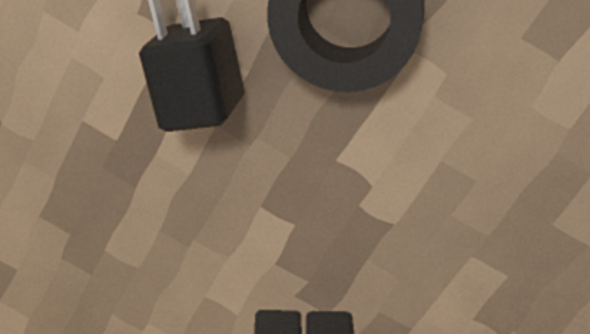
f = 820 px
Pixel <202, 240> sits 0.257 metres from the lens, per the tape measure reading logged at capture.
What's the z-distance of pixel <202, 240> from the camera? 0.257 metres
